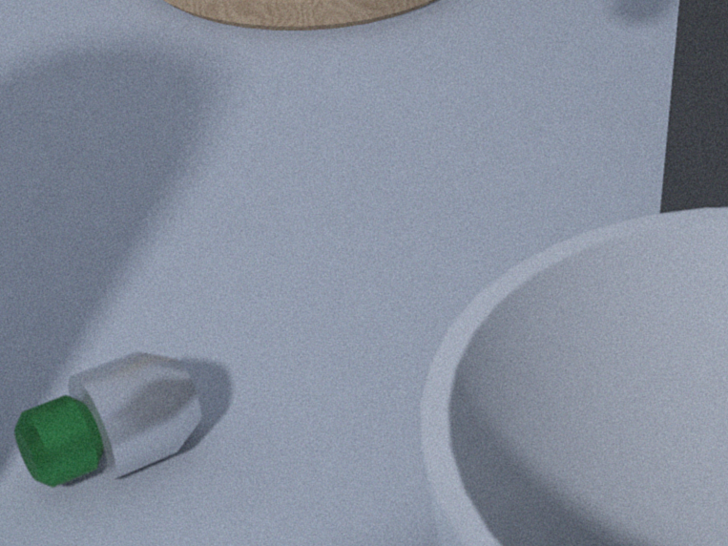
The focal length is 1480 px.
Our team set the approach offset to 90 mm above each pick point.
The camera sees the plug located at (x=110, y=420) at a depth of 292 mm.
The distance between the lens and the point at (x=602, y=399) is 197 mm.
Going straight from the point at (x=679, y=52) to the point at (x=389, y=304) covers 89 mm.
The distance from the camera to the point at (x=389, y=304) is 351 mm.
